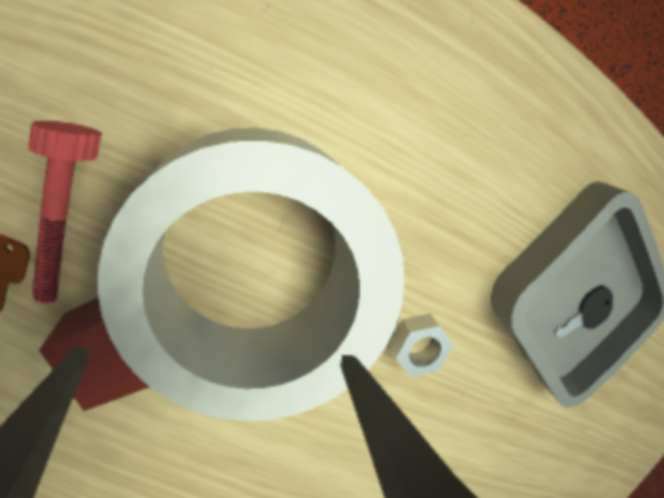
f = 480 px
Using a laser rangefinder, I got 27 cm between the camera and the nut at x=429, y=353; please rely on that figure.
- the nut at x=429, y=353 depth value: 27 cm
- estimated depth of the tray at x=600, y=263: 27.9 cm
